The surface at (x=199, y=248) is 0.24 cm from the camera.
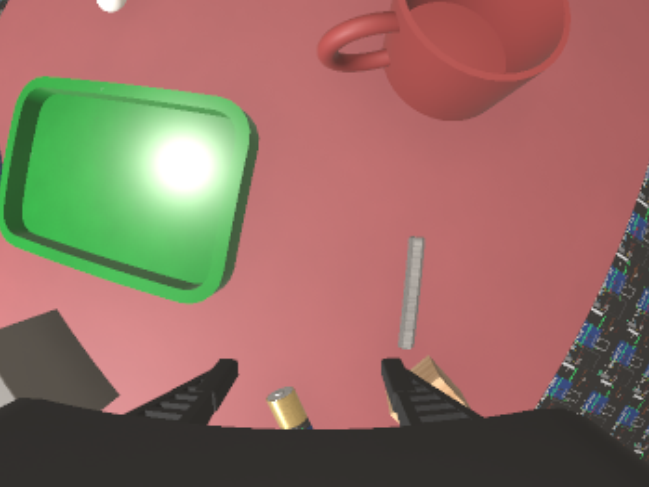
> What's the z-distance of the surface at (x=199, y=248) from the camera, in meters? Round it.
0.24 cm can't be right. It looks like about 0.24 m.
